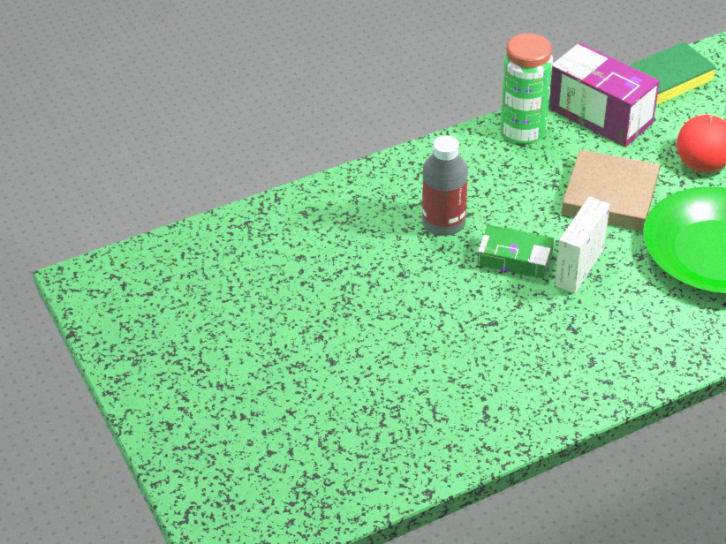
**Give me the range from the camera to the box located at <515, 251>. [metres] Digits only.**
1.85

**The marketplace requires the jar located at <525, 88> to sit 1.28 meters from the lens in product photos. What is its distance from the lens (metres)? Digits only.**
1.96

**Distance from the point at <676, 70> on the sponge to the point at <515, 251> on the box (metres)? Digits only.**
0.43

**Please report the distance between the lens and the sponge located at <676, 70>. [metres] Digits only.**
2.1

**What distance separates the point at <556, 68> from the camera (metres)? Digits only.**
2.02

